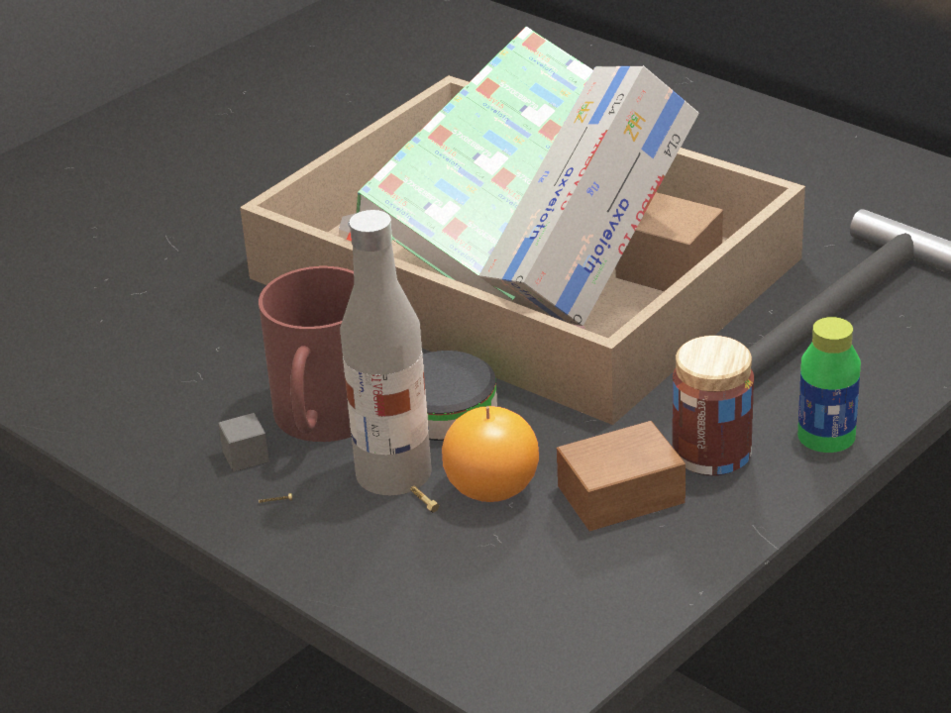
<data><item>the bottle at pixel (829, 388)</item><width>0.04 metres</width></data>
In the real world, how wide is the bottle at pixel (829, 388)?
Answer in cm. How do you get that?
Actual span: about 4.0 cm (as stated)
There's nothing to calculate: the width is 4.0 cm.
